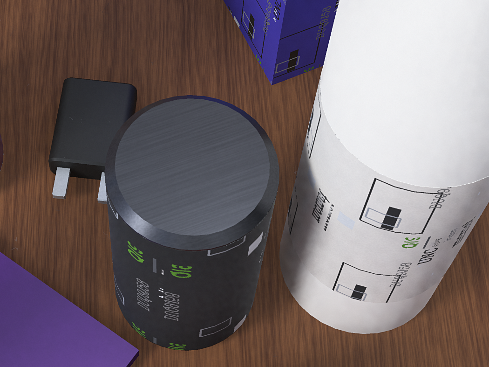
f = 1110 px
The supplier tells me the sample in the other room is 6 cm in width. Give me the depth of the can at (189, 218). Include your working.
Actual span ≈ 6.5 cm
Edges: (109, 230), (271, 215)
Span in pixels = sqrt((271 - 109)^2 + (230 - 215)^2) = 163 px
Distance from the camera = focal length * actual span / span in pixels = 1110 * 6.5 / 163 = 44.3 cm
